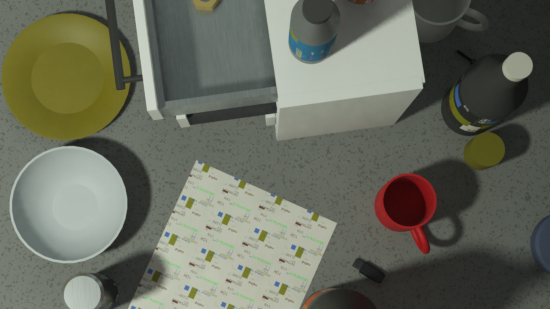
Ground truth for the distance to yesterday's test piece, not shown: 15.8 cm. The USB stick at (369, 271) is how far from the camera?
About 146.4 cm.

